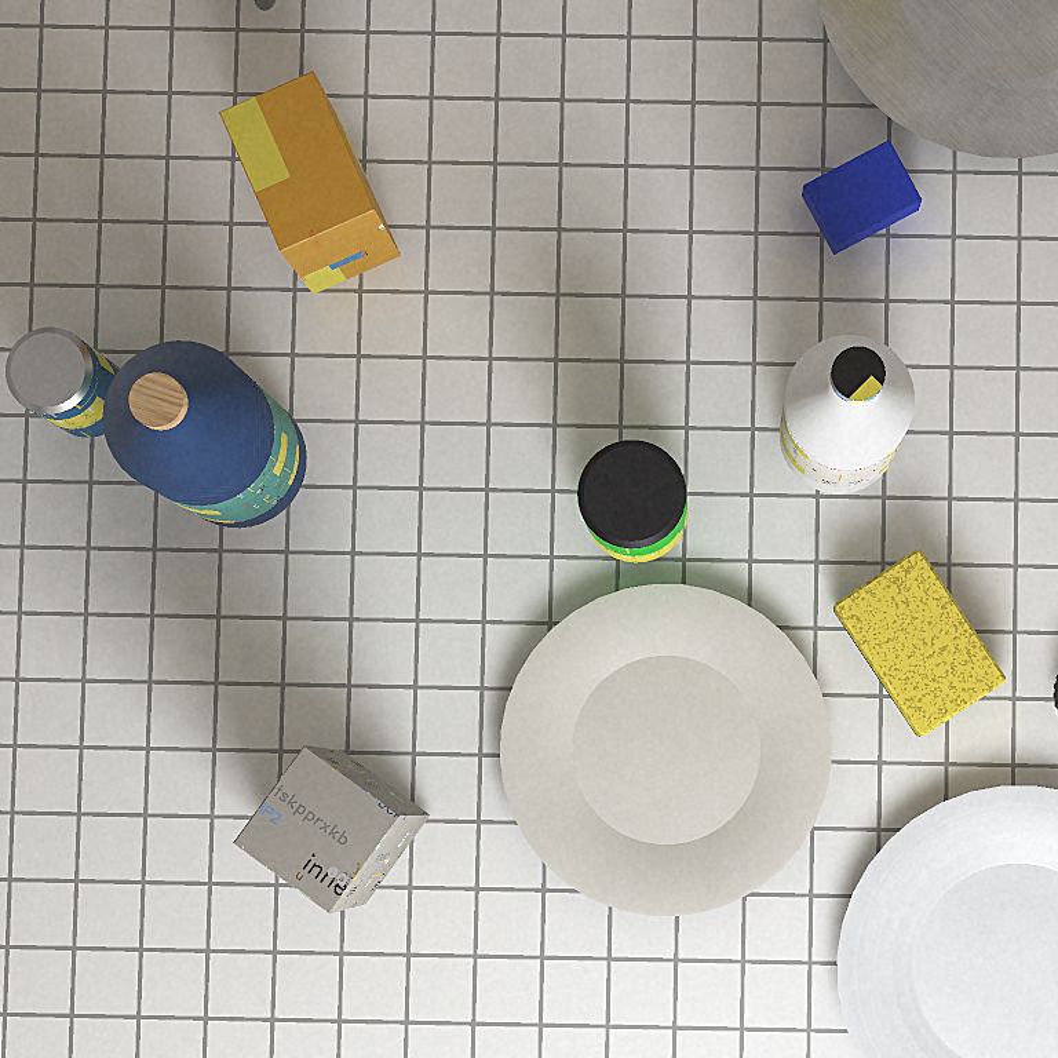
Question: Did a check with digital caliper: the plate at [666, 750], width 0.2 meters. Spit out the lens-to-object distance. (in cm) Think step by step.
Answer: Physical span = 20.0 cm (as stated)
Opposite edges: (500, 750), (831, 750)
Apparent span = 831 - 500 = 331 px
Focal length ~ 3300 px
Depth = focal length * physical span / apparent span = 3300 * 20.0 / 331 = 199.4 cm
